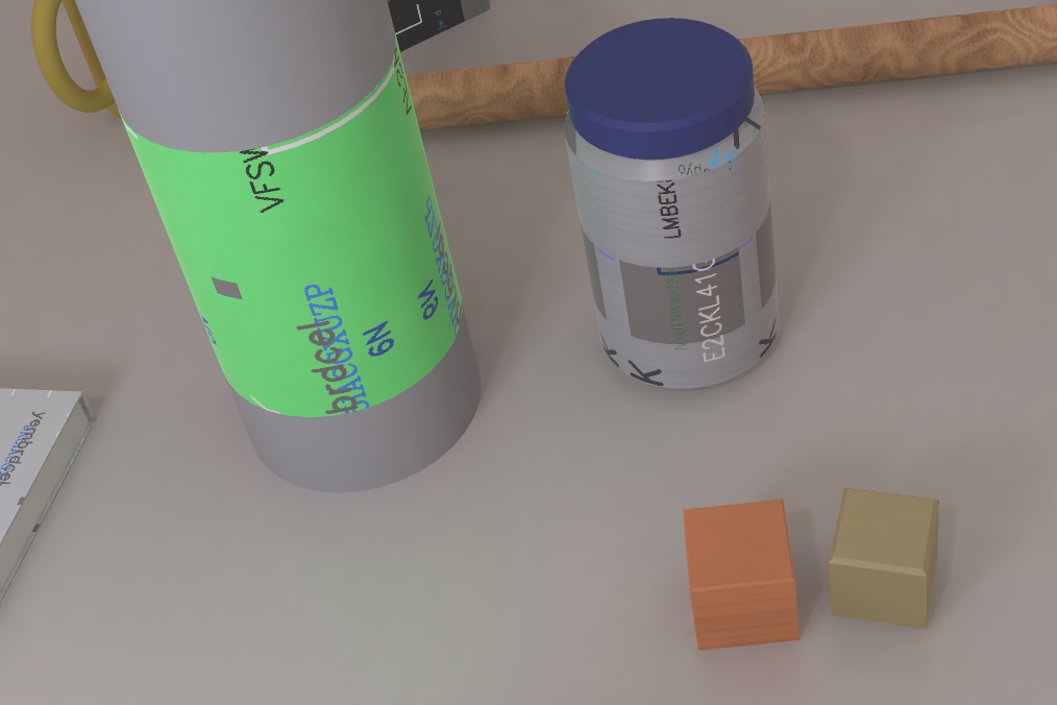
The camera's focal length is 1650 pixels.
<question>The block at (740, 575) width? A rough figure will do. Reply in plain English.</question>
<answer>roughly 3 centimetres</answer>
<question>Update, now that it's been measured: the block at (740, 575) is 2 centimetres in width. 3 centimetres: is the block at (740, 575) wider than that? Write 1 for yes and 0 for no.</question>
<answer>0</answer>
